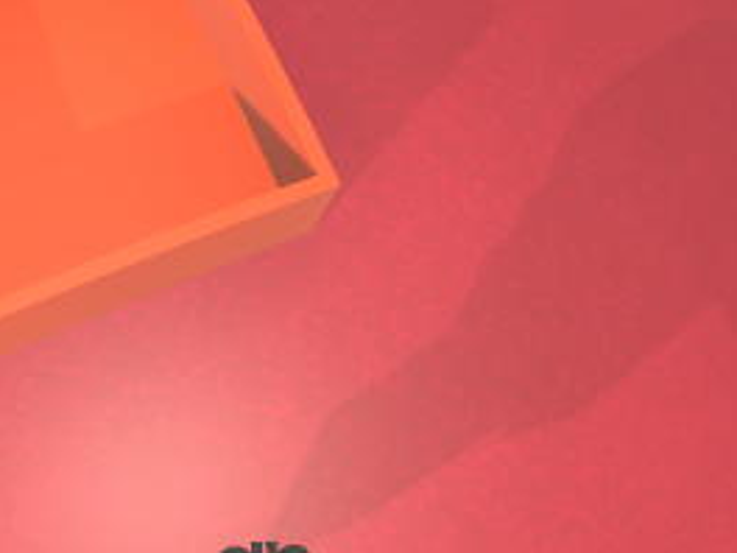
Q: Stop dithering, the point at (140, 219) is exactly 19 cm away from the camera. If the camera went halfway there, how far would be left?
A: 9.5 cm
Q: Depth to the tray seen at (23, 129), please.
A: 18.6 cm
